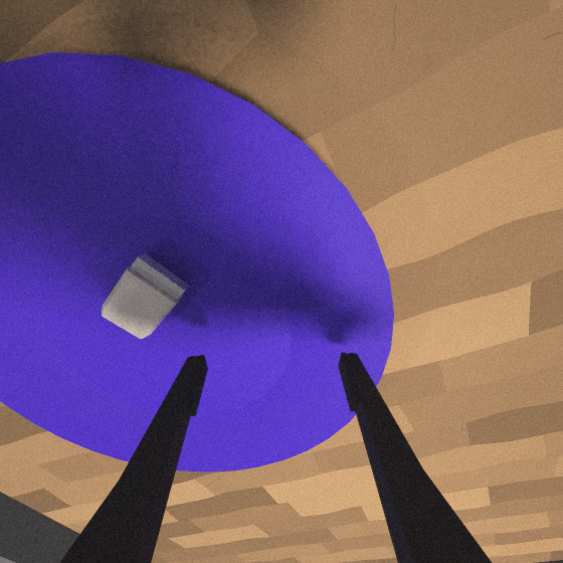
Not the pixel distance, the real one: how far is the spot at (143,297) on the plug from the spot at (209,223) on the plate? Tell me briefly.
Close to 2 inches.
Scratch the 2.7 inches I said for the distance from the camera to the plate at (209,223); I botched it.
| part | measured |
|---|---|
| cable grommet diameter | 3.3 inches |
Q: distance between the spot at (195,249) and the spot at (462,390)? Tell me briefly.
It comes to 7.9 inches.
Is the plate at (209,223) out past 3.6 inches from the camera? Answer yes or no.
Yes
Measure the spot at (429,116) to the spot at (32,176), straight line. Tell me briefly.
Around 6.6 inches, point to point.
